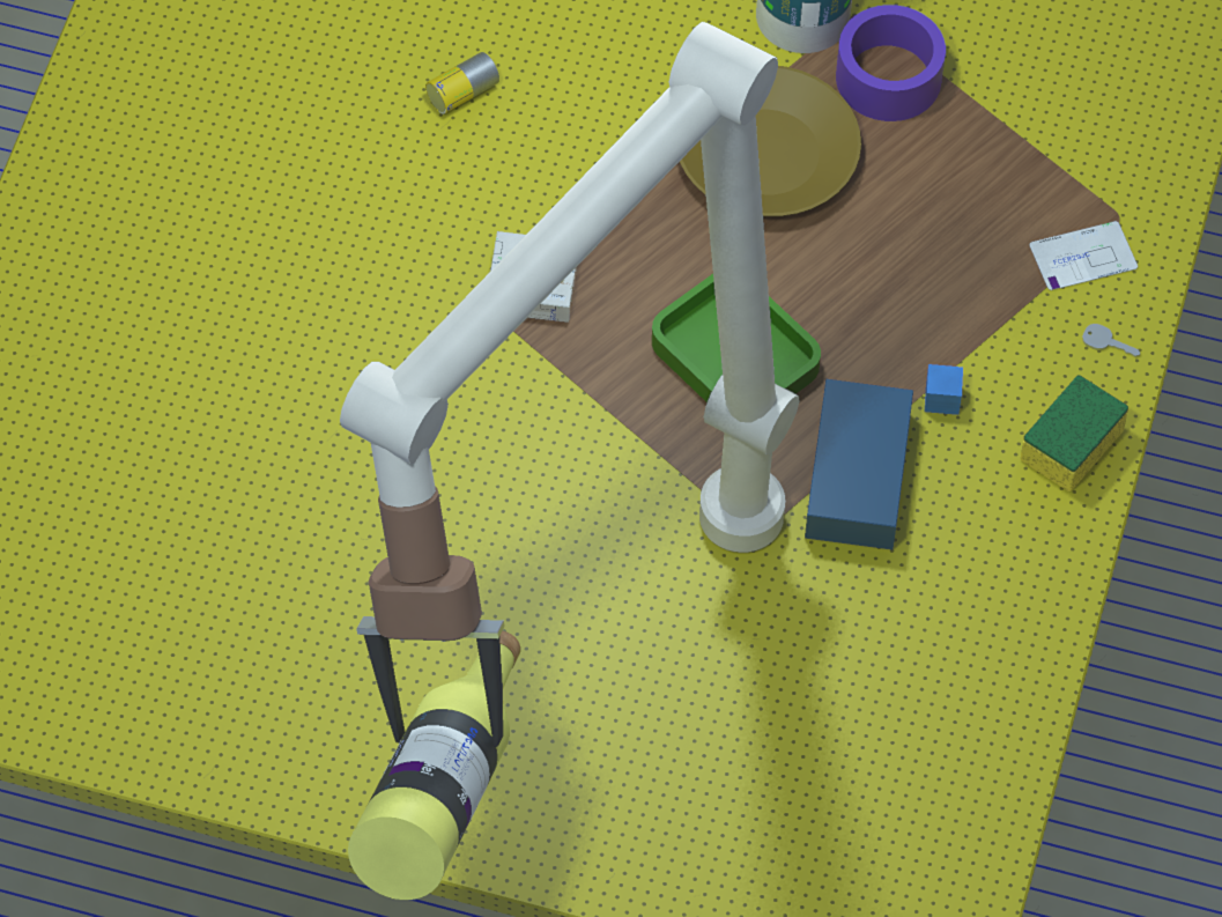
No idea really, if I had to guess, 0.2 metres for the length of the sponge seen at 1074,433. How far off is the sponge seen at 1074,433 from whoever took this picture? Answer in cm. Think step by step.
Physical size ≈ 9.3 cm
Edge pixels: (1040, 472), (1108, 393)
Size in the image = sqrt((1108 - 1040)^2 + (472 - 393)^2) = 104 px
Focal length ≈ 5220 px
Distance = focal length * physical size / size in the image = 5220 * 9.3 / 104 = 466.8 cm
